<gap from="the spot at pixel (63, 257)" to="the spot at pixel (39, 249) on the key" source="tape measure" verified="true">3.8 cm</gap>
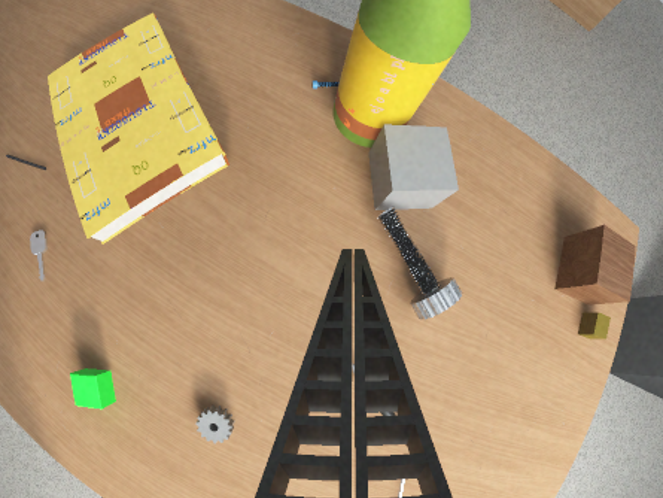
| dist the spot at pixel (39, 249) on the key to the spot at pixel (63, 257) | 3.8 cm |
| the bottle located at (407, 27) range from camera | 19.1 cm |
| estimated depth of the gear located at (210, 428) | 29.2 cm |
